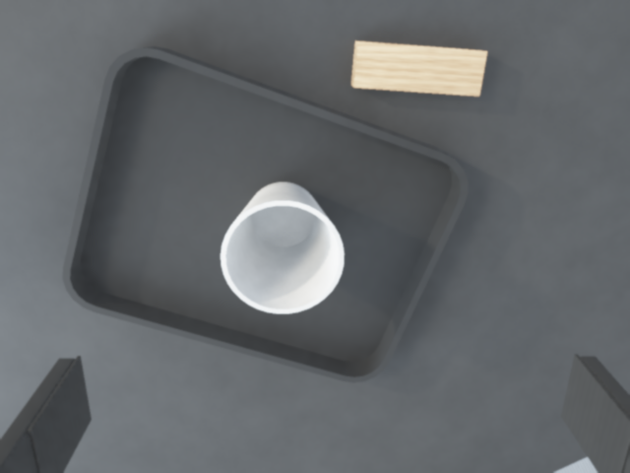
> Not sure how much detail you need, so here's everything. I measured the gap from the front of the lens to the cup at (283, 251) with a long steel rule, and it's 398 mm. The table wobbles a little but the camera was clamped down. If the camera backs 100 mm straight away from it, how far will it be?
It works out to 498 mm.
